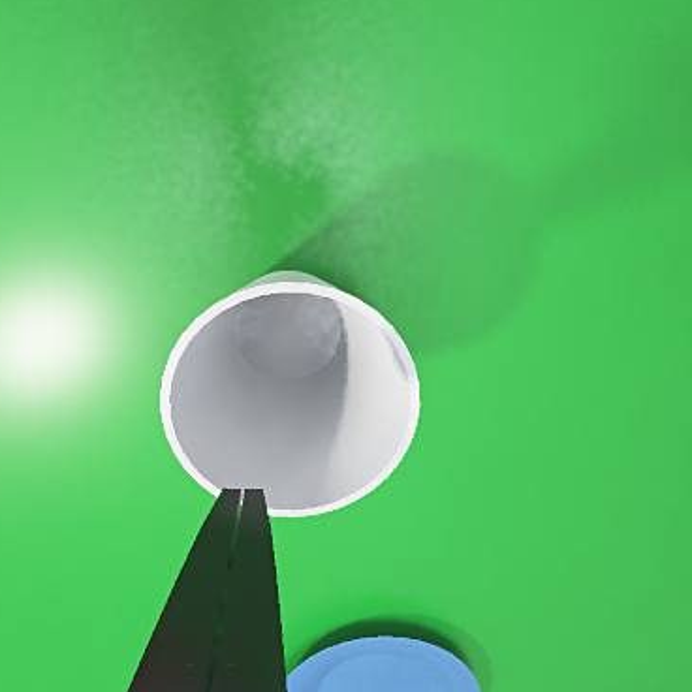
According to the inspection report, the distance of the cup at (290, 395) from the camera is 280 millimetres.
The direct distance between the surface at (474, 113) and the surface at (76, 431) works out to 302 millimetres.
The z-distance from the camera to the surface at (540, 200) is 286 millimetres.
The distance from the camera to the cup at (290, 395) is 280 millimetres.
